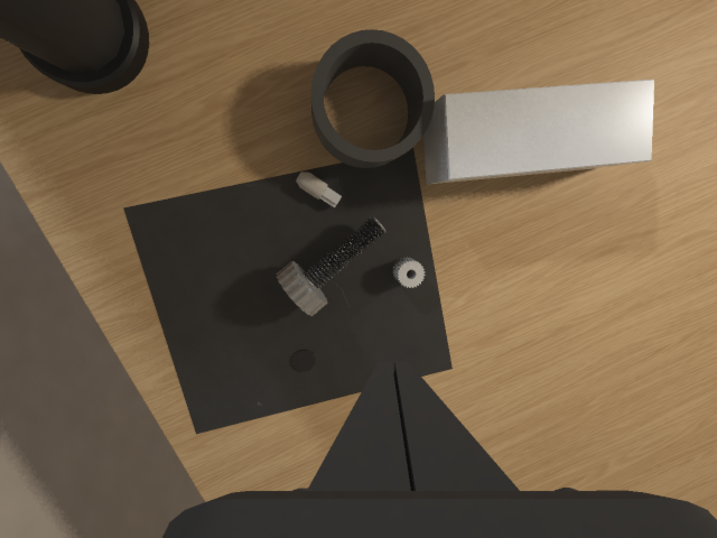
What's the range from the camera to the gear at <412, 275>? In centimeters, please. I'd say 34.7 centimetres.
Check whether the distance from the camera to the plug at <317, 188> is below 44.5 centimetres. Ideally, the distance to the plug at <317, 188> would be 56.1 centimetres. Yes
